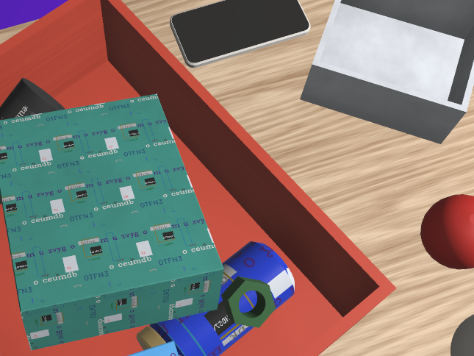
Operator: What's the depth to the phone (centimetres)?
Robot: 79.1 centimetres
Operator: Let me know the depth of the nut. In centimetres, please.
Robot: 61.3 centimetres
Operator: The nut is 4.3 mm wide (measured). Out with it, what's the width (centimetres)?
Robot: 4.3 mm can't be right. It looks like about 4.3 centimetres.
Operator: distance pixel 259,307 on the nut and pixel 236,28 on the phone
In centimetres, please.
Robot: 34.7 centimetres
